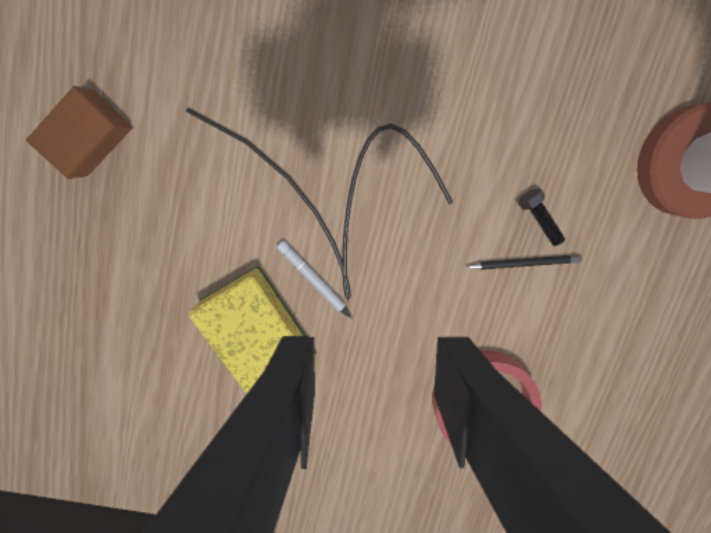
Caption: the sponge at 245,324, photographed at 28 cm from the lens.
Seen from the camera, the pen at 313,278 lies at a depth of 29.3 cm.
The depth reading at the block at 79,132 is 25.1 cm.
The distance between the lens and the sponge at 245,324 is 28 cm.
